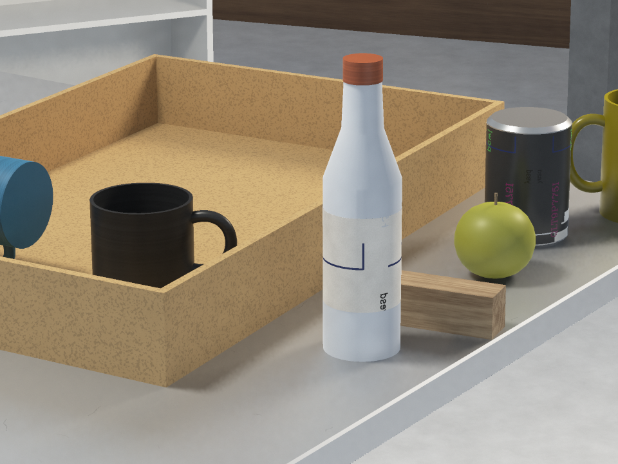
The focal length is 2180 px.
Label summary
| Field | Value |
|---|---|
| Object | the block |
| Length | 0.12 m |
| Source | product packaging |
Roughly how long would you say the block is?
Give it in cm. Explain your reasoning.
Real size = 12.0 cm (your figure)
Answer: 12.0 cm
